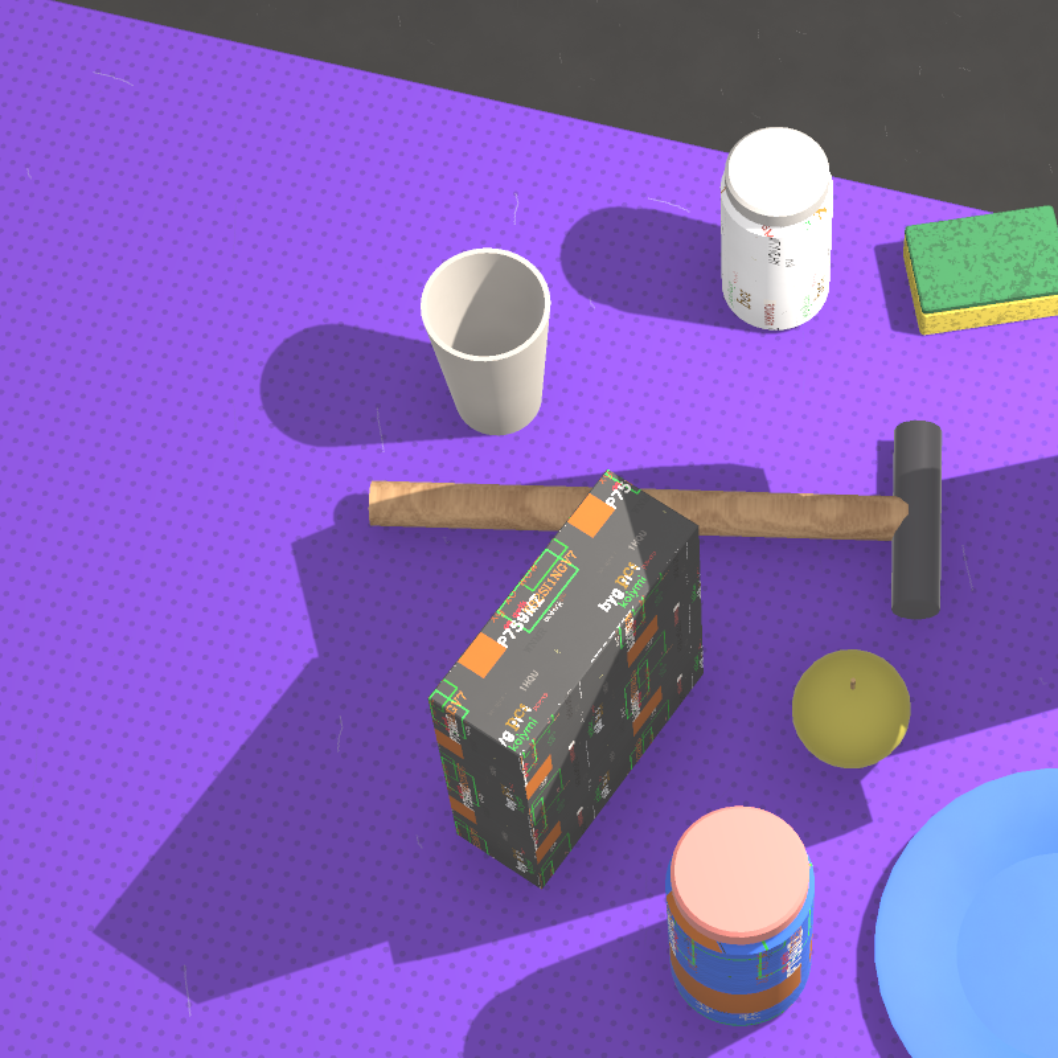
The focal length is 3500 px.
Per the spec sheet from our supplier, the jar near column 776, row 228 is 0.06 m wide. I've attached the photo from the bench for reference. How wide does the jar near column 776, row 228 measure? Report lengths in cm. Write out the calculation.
Real size ≈ 6.0 cm (as stated)
Answer: 6.0 cm
